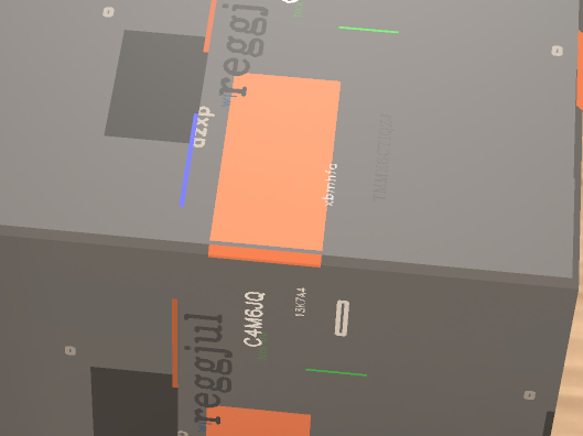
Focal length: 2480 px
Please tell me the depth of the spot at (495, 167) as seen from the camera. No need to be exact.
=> 28 cm
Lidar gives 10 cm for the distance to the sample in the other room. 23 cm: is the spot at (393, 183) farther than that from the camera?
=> Yes
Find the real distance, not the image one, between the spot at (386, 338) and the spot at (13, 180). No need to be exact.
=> 4 cm
